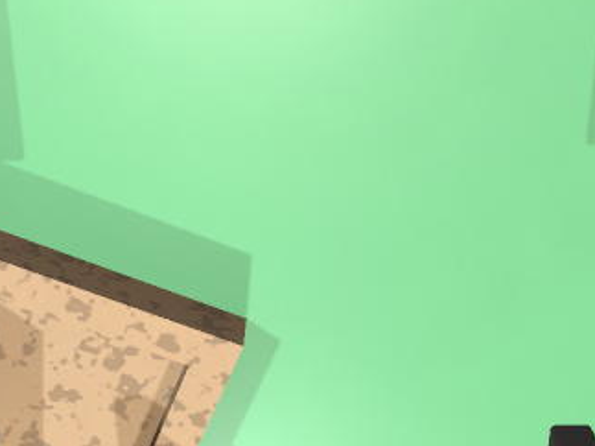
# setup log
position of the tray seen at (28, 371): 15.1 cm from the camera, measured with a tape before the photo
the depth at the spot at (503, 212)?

14.2 cm

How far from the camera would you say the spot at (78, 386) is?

15.2 cm

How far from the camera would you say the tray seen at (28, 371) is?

15.1 cm

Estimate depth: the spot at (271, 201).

14.2 cm

